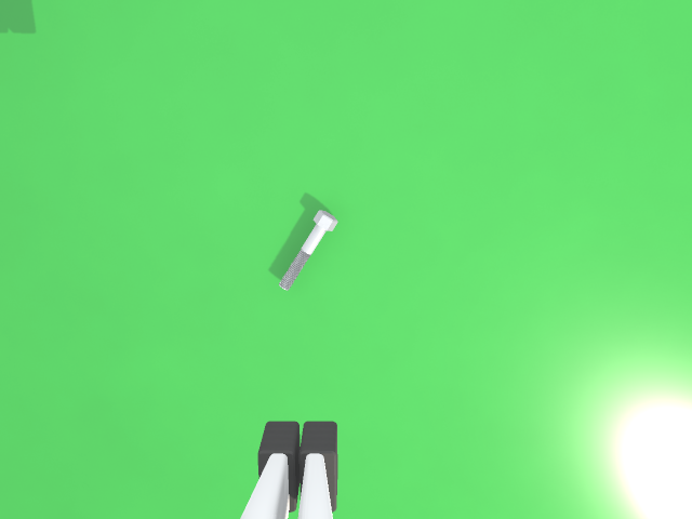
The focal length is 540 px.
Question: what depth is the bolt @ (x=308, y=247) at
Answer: 26 cm

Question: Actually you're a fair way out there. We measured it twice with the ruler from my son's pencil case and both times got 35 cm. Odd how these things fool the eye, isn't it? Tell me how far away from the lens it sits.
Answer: 35 cm

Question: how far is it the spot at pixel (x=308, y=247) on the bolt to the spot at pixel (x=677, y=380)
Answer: 27 cm

